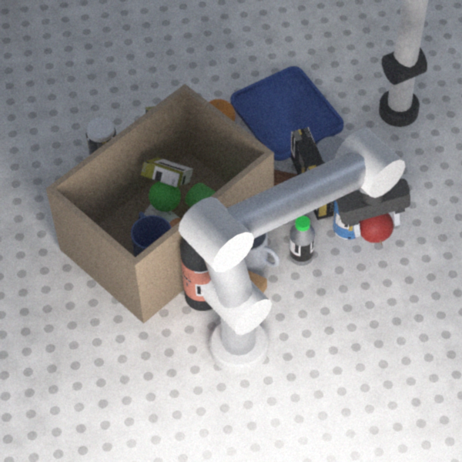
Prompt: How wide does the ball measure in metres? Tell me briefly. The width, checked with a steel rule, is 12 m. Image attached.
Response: It looks closer to 0.06 m, so I'd double-check that 12 m.

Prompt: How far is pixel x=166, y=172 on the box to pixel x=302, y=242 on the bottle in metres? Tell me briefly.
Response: They're about 0.32 m apart.

